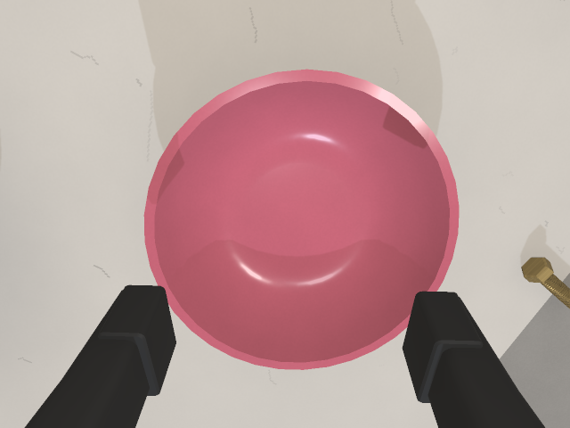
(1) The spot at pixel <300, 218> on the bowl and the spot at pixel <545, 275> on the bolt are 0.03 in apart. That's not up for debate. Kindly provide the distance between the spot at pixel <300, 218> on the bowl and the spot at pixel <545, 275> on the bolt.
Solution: That 0.03 in doesn't fit this picture. I'd estimate 3.8 in.
